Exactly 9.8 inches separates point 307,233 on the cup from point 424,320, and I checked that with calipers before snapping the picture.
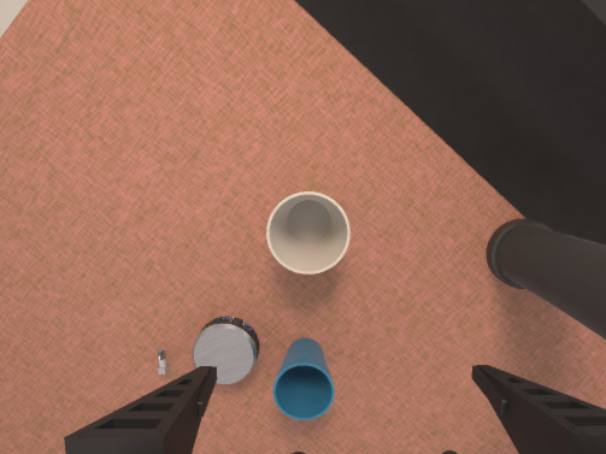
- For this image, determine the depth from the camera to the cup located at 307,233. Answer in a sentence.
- The distance from the camera to the cup located at 307,233 is 26.4 inches.
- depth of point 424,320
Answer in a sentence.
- In camera coordinates, point 424,320 has a depth of 27.3 inches.
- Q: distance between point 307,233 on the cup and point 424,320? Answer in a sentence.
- From point 307,233 on the cup to point 424,320 it is 9.8 inches.
